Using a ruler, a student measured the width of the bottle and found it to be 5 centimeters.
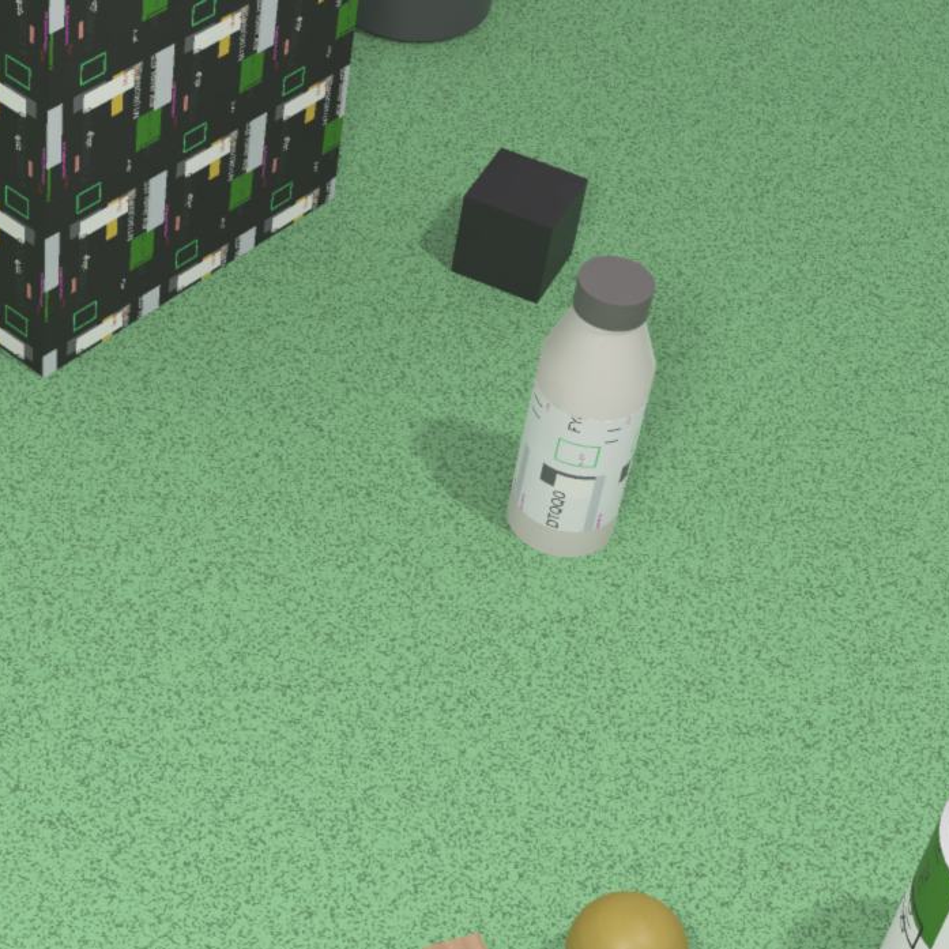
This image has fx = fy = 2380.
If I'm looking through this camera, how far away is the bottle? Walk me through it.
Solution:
Real size ≈ 5.0 cm (as stated)
Opposite edges: (531, 392), (641, 419)
Apparent size = √((641 − 531)² + (419 − 392)²) = 113 px
Depth = focal length × real size ÷ apparent size = 2380 × 5.0 ÷ 113 = 105.3 cm
